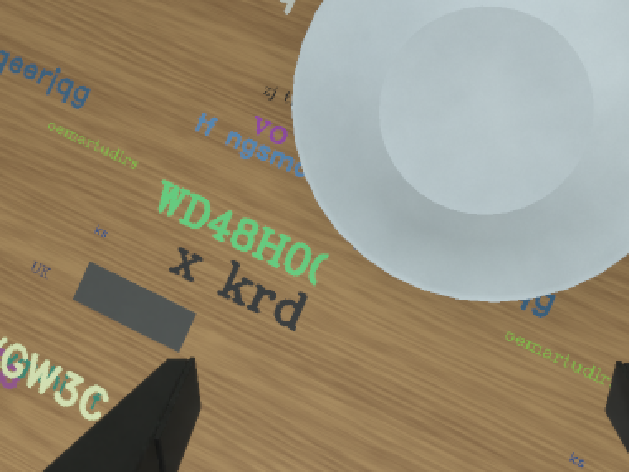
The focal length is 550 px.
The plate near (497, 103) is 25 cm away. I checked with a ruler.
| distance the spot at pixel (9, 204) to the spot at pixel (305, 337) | 17 cm. |
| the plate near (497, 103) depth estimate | 25 cm. |
